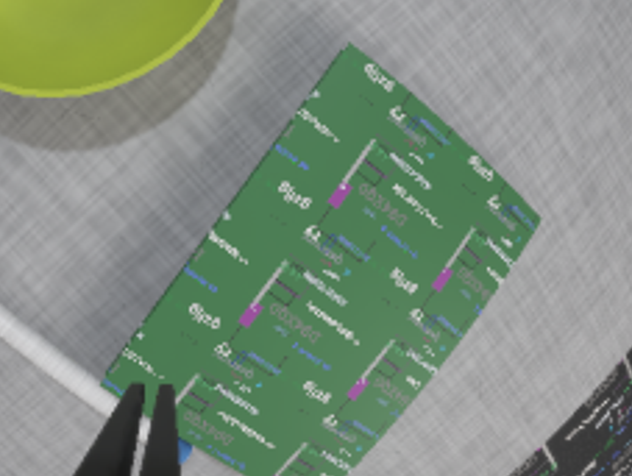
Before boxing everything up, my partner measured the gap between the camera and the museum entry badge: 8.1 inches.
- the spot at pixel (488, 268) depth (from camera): 10.2 inches
